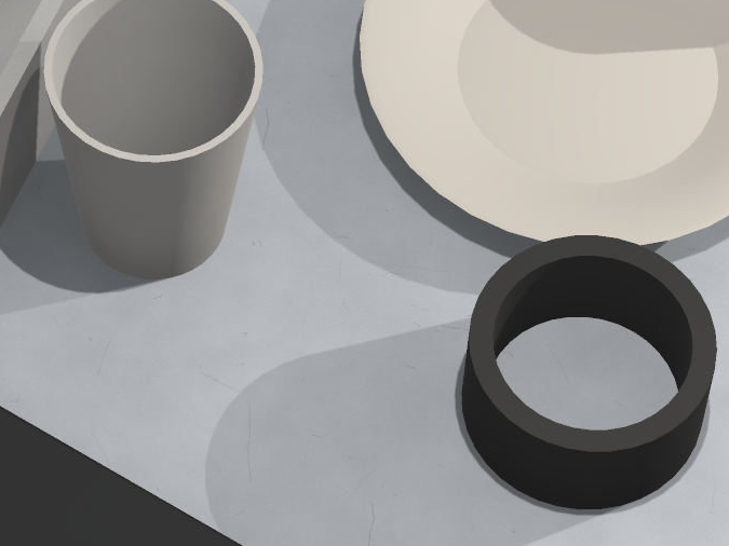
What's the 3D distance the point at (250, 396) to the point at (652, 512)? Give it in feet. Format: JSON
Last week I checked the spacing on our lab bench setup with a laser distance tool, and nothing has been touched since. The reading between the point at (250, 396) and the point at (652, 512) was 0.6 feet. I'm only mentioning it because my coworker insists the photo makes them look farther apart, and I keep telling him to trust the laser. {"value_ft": 0.6}
